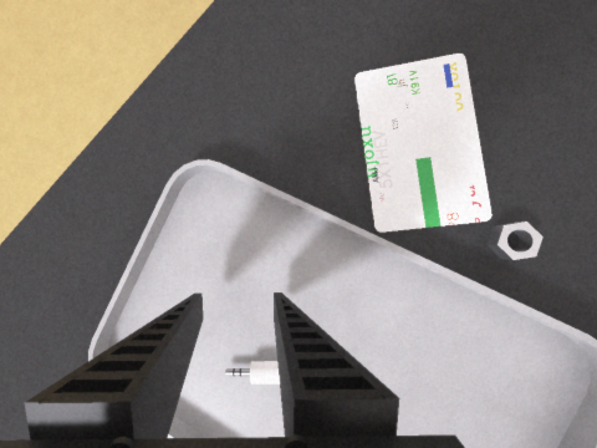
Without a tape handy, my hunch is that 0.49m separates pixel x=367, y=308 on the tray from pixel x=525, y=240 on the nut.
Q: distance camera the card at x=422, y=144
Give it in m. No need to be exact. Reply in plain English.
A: Maybe 0.16m.
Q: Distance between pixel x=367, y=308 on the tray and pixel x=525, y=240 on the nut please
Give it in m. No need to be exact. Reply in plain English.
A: Straight line: 0.08m.
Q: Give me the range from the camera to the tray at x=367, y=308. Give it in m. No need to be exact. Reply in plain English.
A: Estimated at 0.15m.
